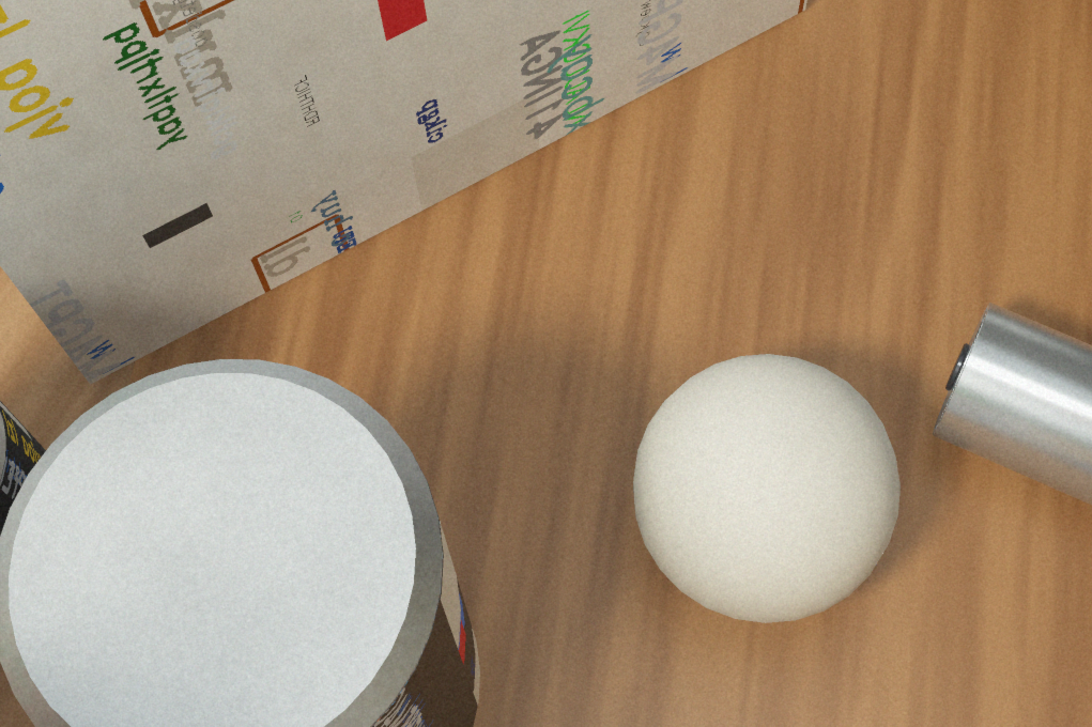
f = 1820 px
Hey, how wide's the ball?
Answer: 2.2 in
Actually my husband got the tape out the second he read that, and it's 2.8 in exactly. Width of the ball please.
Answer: 2.8 in
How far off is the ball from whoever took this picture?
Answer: 18.4 in
